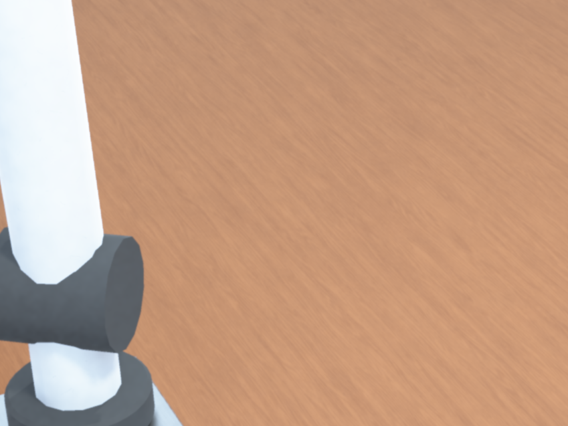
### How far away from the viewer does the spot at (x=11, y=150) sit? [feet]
~4.7 feet

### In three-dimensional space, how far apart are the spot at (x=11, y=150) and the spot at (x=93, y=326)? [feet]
~0.6 feet

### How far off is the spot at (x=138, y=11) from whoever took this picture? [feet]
~12.9 feet

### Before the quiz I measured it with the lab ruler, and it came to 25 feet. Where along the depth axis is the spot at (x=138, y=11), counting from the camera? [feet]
25 feet

